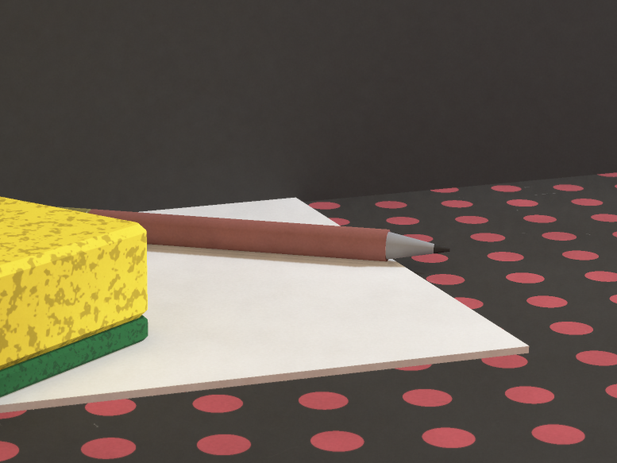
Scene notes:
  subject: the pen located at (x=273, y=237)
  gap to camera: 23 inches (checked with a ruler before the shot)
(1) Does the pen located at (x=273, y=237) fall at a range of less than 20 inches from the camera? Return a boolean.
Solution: false
